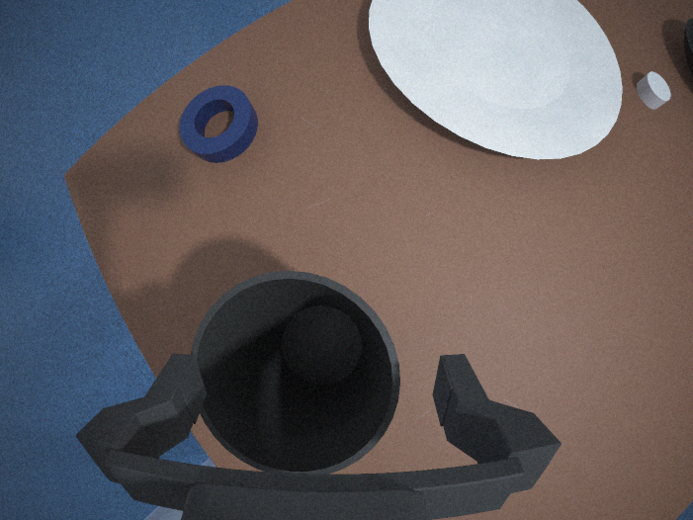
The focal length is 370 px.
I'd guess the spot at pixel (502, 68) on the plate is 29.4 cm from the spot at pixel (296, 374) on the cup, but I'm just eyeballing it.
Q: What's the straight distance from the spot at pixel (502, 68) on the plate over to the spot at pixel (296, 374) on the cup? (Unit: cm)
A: 28.1
